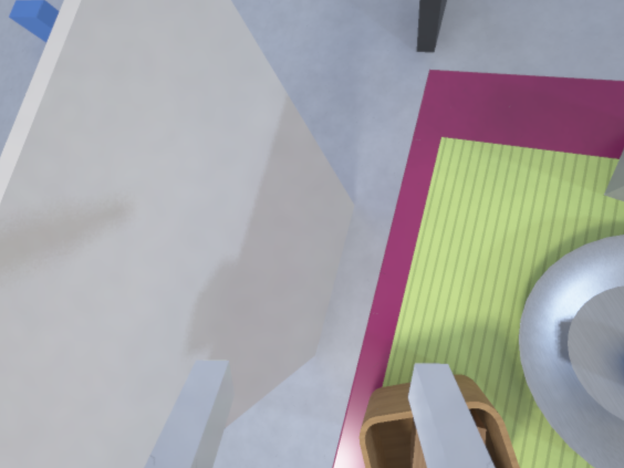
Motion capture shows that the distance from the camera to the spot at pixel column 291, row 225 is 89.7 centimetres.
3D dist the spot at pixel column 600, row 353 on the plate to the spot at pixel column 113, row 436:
66.9 centimetres
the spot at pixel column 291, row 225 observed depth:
89.7 centimetres
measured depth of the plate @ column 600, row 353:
34.7 centimetres
